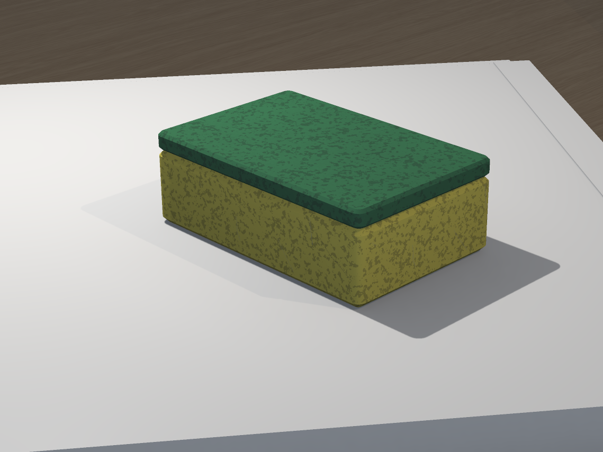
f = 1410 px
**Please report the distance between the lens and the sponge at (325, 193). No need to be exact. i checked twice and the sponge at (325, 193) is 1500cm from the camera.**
It looks closer to 41cm, so I'd double-check that 1500cm.

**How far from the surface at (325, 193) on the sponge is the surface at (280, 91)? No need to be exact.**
19cm.

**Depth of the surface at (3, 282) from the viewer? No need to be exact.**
43cm.

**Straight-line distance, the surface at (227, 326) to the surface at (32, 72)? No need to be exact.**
166cm.

